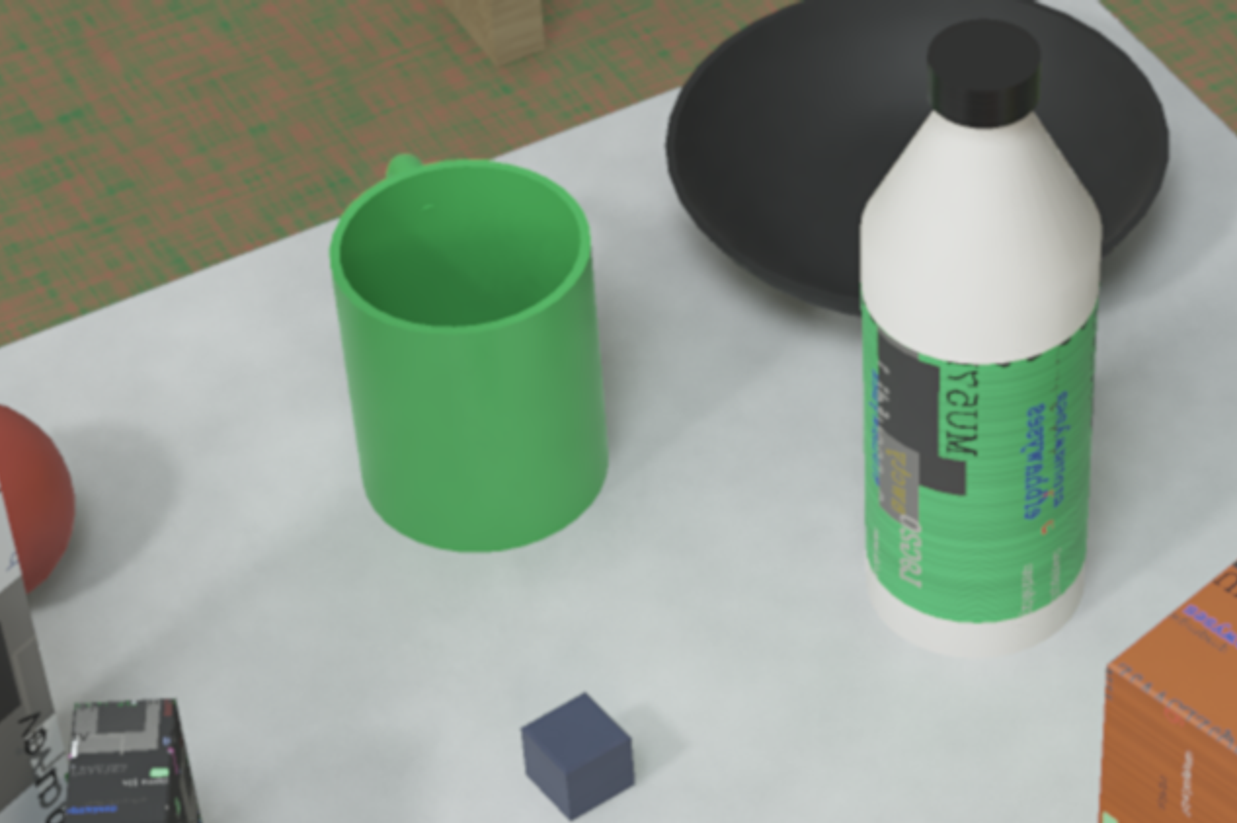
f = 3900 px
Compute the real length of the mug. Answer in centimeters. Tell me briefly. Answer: About 11.8 cm, I think.
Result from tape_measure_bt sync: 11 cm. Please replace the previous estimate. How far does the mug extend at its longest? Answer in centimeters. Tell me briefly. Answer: Based on your figure, 11 cm.
